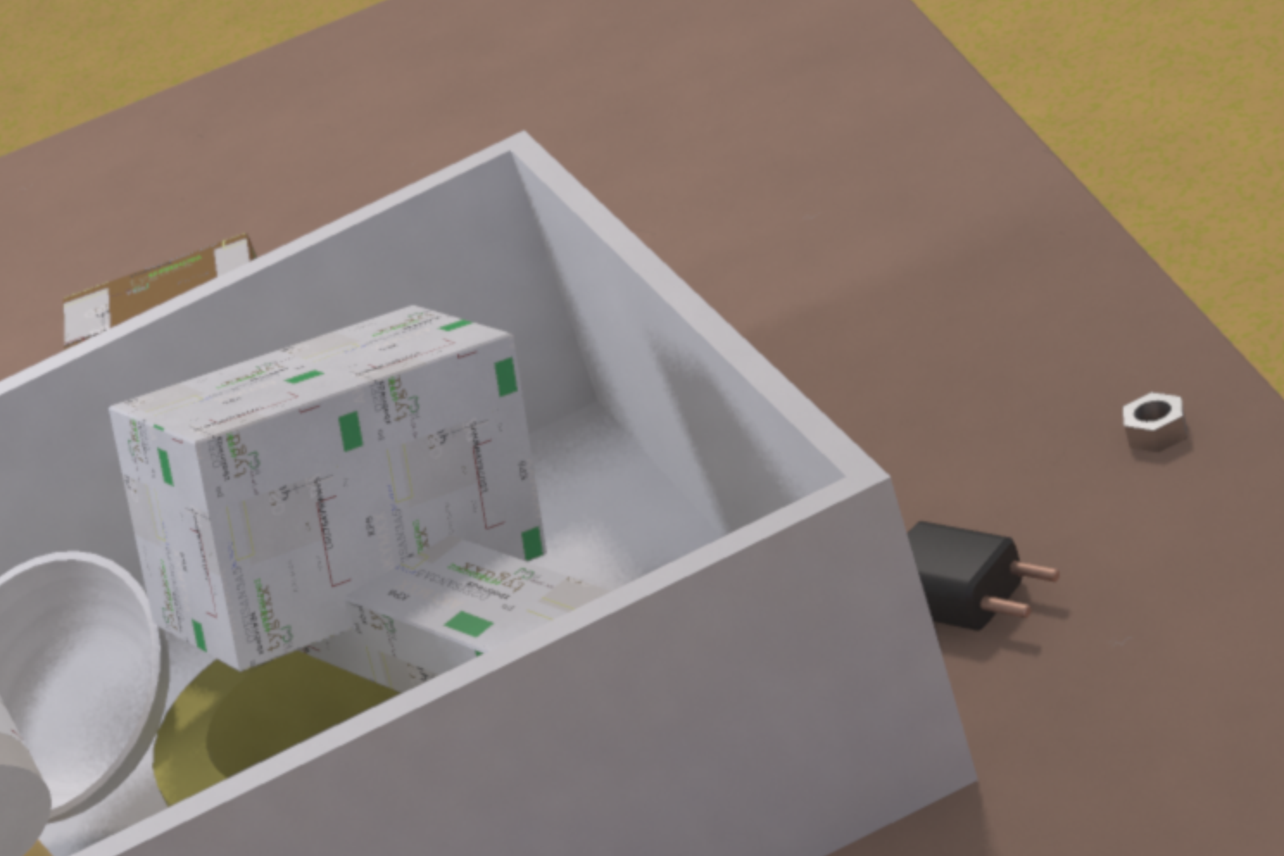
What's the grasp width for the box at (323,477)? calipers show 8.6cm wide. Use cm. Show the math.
Physical size = 8.6 cm (your figure)
There's nothing to calculate: the width is 8.6 cm.
